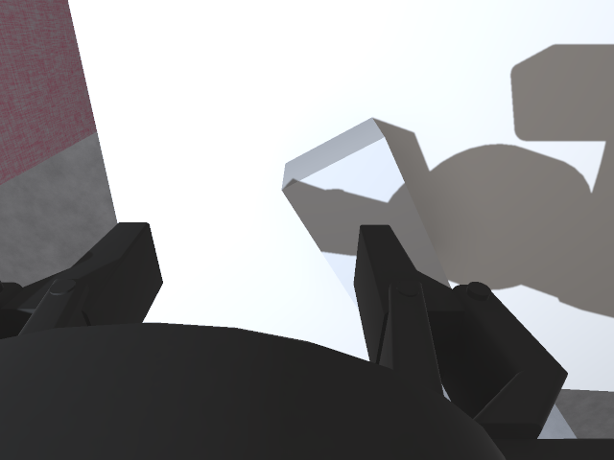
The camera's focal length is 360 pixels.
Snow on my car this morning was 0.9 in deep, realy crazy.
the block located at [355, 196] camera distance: 6.8 in.
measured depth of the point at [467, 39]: 6.7 in.
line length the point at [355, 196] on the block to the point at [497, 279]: 5.5 in.
